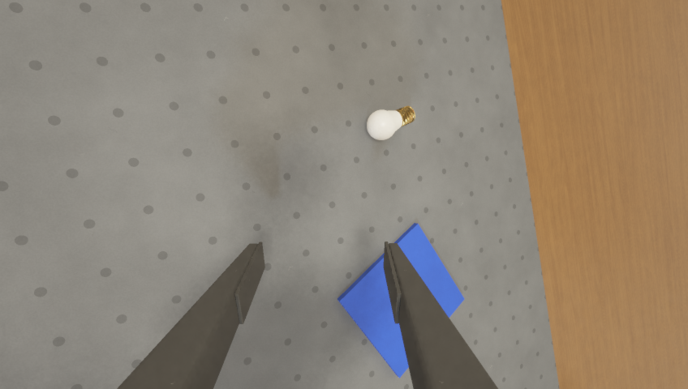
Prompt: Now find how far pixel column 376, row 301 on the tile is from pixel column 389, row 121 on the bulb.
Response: Estimated: 0.139 m.

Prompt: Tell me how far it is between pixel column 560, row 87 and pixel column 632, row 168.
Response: ~0.957 m

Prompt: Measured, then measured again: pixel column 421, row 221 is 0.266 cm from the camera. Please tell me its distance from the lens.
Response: I think there's been a mix-up: it looks like 0.266 m, not 0.266 cm.

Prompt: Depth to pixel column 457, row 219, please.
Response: Its depth is about 0.284 m.

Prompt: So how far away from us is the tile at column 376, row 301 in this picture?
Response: 0.242 m or so.

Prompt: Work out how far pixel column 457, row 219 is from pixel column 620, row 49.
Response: About 2.65 m.

